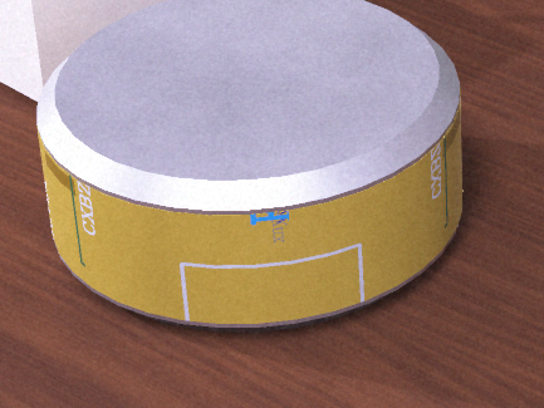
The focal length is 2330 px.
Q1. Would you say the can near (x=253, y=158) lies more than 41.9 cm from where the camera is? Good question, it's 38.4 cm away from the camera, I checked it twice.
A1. no

